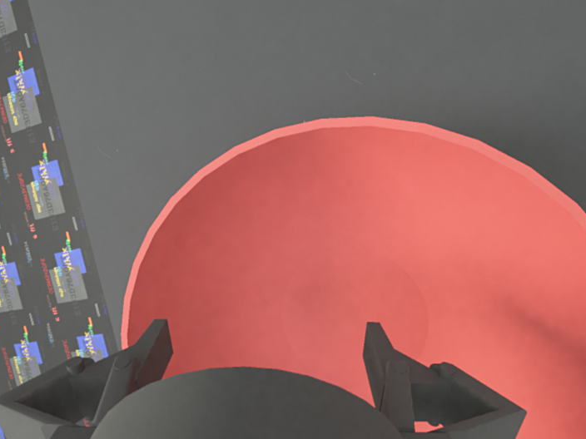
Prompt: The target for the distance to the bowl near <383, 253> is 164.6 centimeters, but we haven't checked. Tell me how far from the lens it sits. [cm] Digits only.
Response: 17.1

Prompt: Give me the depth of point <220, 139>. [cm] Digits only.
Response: 19

